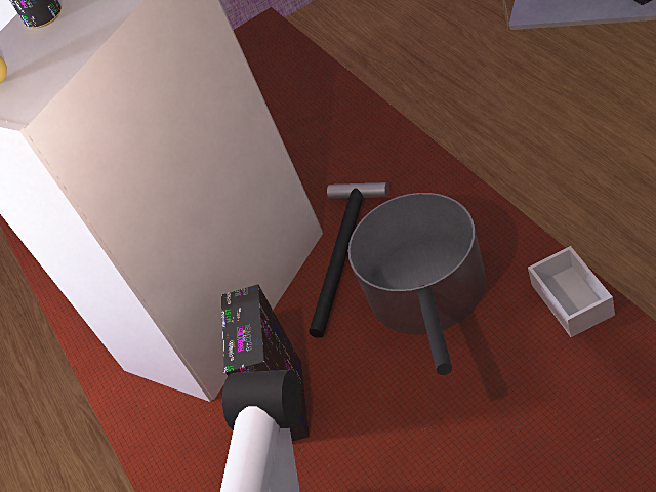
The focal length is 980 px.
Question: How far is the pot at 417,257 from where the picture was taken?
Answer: 1621 mm

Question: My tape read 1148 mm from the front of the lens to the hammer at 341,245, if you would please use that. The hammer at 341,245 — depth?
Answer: 1148 mm

